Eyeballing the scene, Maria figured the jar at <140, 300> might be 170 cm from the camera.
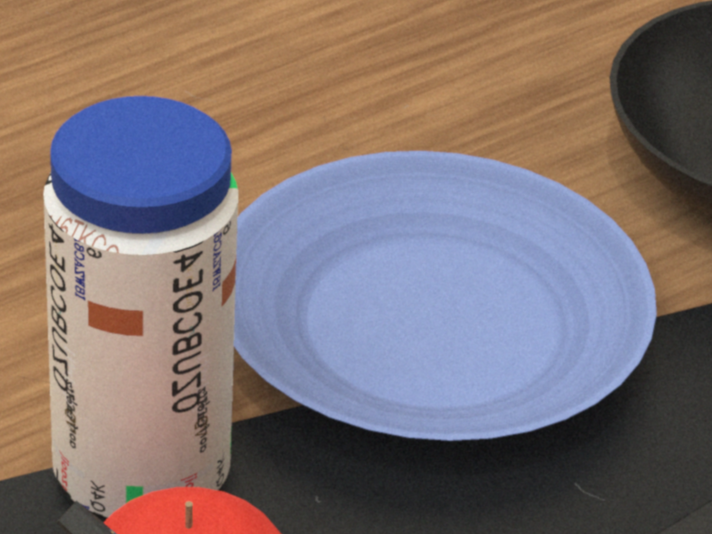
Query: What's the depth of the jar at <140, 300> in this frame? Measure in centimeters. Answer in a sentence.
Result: The camera depth at the jar at <140, 300> is 85.2 centimeters.
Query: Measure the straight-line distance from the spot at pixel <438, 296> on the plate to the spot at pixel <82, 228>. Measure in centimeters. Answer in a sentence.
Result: The vector from the spot at pixel <438, 296> on the plate to the spot at pixel <82, 228> has a length of 22.4 centimeters.
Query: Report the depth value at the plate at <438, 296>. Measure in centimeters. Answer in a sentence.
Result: The distance between the lens and the plate at <438, 296> is 102.8 centimeters.
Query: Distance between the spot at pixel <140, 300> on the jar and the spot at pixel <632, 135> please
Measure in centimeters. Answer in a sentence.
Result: In the real scene, the spot at pixel <140, 300> on the jar and the spot at pixel <632, 135> are separated by 28.3 centimeters, point to point.
